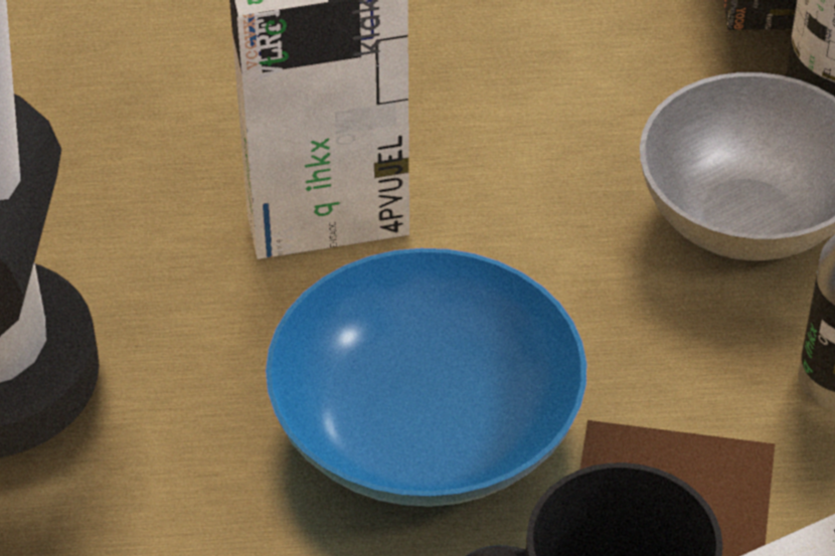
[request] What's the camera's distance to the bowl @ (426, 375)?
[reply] 1.34 m.
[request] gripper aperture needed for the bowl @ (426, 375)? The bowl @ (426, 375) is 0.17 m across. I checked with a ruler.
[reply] 0.17 m.
